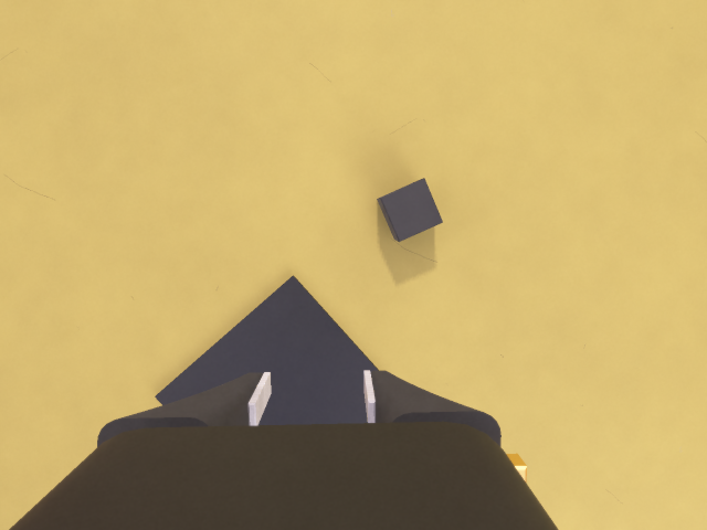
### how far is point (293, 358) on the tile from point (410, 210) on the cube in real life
99 mm

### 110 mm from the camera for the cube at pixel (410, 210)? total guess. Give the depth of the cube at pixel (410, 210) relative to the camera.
206 mm

